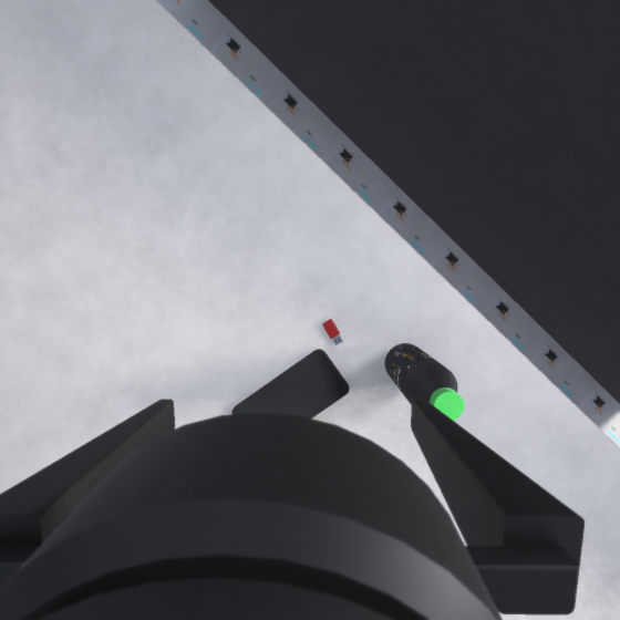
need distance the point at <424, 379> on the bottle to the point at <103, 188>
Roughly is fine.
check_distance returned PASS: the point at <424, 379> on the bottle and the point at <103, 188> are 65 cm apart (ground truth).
65 cm
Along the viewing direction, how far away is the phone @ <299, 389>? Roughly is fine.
72 cm
